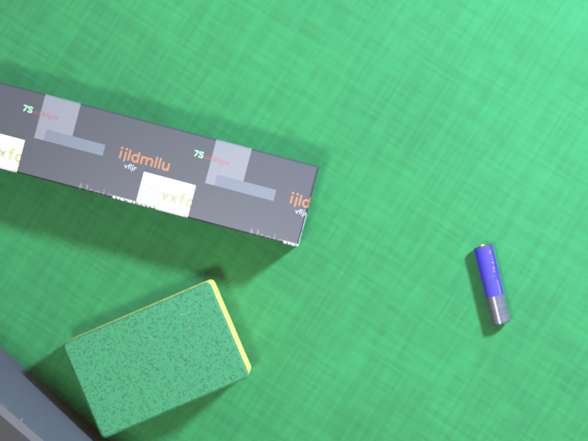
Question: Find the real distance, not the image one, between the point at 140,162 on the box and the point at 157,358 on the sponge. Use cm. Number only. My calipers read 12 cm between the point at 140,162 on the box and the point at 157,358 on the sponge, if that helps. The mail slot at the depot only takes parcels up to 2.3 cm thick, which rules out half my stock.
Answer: 12

